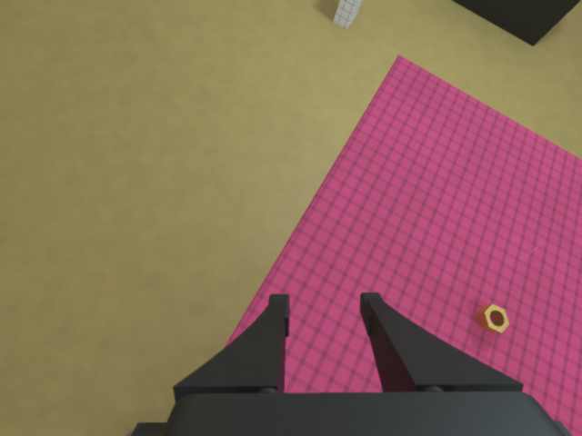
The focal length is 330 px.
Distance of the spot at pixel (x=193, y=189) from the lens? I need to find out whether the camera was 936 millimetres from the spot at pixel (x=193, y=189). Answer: Somewhere near 1241 millimetres.
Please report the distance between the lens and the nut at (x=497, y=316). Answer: It's roughly 269 millimetres from the lens.
